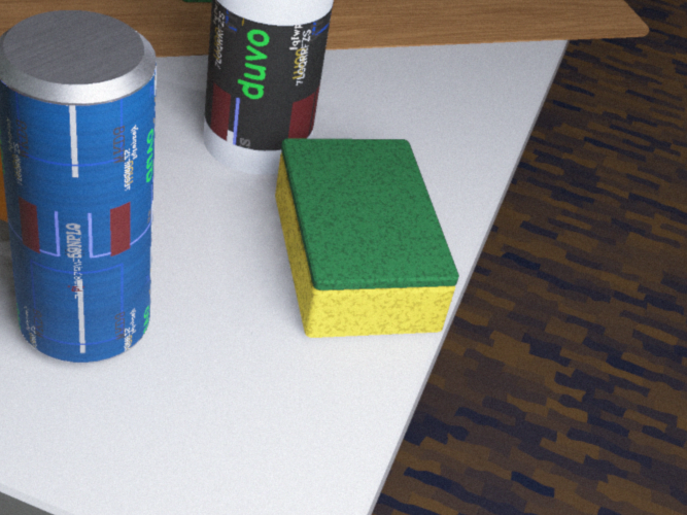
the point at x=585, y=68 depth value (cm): 195
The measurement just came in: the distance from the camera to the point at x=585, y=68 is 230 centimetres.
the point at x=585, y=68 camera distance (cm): 230
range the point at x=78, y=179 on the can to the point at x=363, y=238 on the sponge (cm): 16
